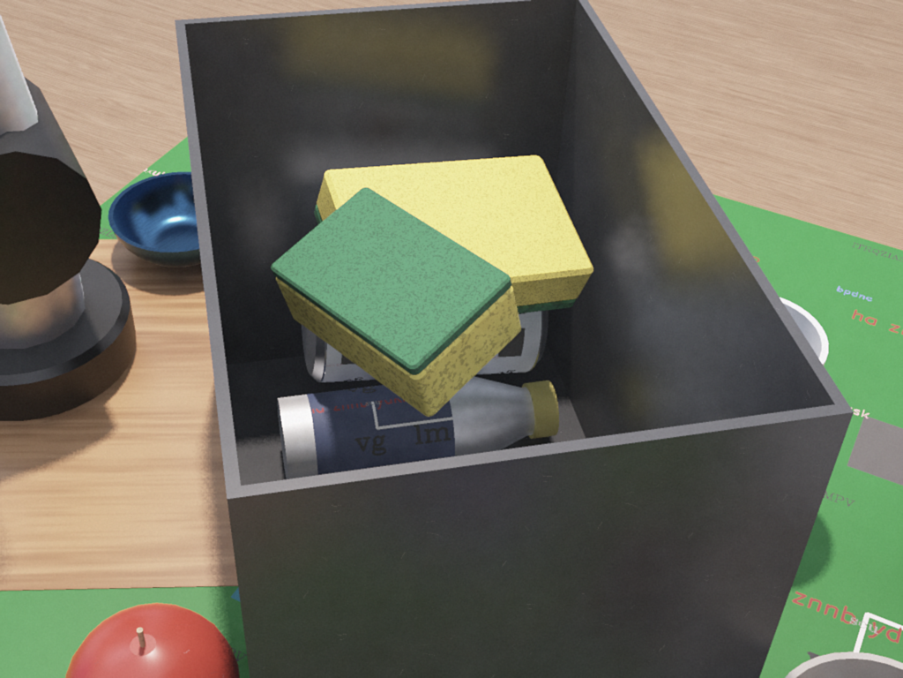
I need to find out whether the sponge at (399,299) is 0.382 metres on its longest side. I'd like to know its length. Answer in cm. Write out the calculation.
Depth ≈ 50.1 cm
Edge pixels: (311, 230), (489, 361)
Apparent size = √((489 − 311)² + (361 − 230)²) = 221 px
Focal length ≈ 1230 px
Actual size = depth × apparent size ÷ focal length = 50.1 × 221 ÷ 1230 = 9.0 cm
